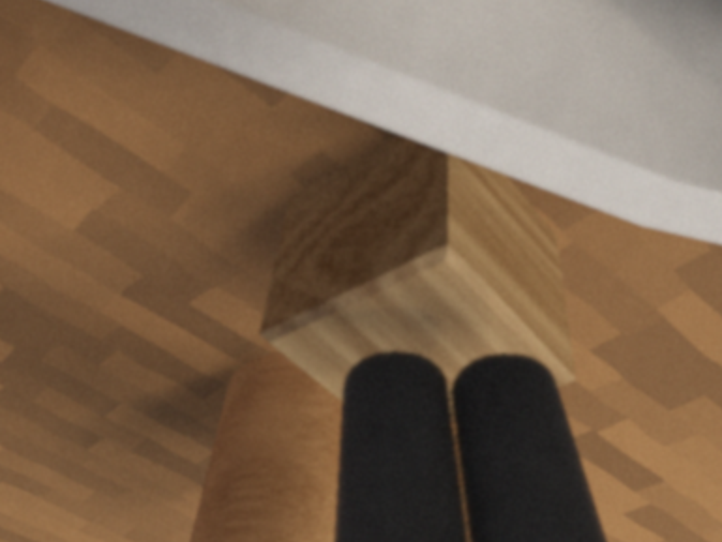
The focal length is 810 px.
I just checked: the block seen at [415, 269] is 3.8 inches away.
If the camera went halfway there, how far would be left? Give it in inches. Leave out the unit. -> 1.9
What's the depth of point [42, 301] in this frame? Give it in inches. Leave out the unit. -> 6.1
